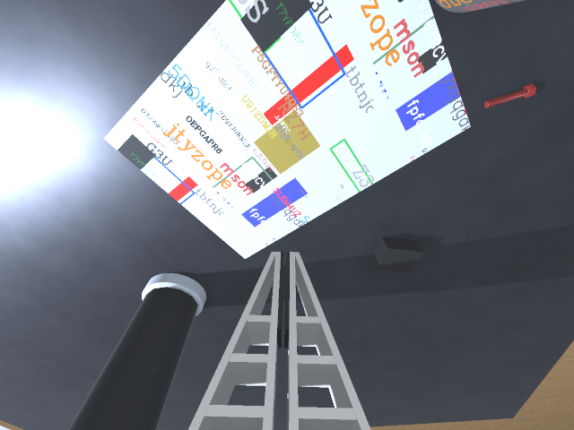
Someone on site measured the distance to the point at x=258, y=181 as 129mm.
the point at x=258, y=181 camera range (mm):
129
